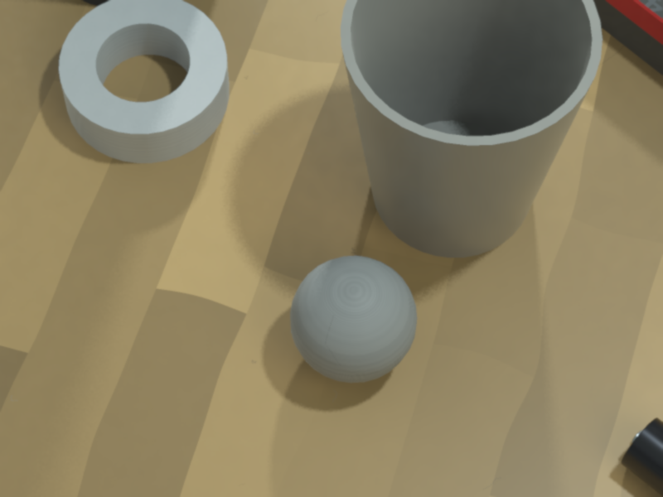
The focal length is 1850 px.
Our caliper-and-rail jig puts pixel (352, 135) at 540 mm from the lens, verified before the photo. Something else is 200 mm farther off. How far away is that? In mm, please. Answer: 740 mm
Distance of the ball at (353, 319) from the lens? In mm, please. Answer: 476 mm
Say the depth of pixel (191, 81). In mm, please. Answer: 529 mm
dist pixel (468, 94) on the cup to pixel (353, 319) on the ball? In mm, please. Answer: 88 mm
